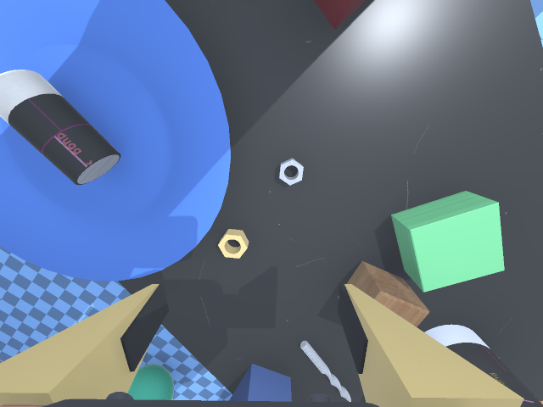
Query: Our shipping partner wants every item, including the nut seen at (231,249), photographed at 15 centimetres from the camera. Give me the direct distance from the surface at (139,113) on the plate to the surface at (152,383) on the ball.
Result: 18.7 centimetres.
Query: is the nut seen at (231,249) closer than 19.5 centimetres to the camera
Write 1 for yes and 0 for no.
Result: 1
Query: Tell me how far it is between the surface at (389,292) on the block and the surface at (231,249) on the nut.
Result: 9.7 centimetres.
